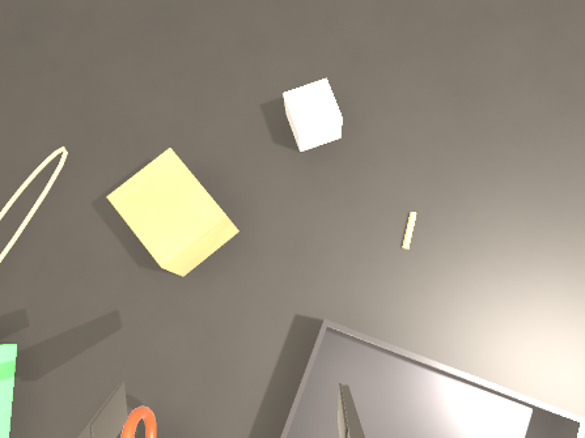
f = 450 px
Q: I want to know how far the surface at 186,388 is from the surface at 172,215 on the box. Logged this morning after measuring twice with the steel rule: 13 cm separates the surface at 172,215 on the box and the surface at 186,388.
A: 13 cm.
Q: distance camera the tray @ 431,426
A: 30.8 cm.
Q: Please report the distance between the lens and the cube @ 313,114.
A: 33.7 cm.
